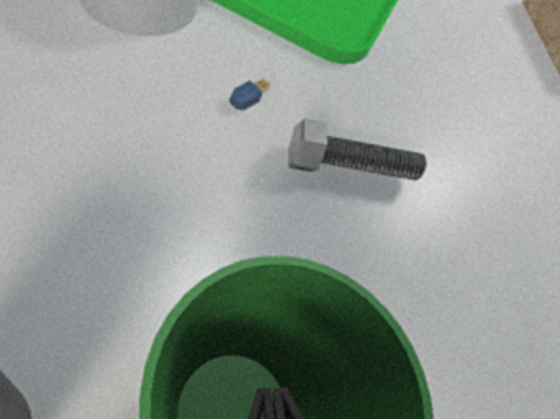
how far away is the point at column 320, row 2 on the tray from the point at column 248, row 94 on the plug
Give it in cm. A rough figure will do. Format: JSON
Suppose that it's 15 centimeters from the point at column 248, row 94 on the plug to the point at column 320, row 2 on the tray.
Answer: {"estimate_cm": 15}
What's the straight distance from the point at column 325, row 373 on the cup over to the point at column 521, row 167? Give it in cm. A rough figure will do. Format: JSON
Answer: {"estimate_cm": 27}
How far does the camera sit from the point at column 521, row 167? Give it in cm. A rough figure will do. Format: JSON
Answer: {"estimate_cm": 35}
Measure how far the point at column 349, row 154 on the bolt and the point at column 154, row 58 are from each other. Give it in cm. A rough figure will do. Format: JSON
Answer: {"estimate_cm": 16}
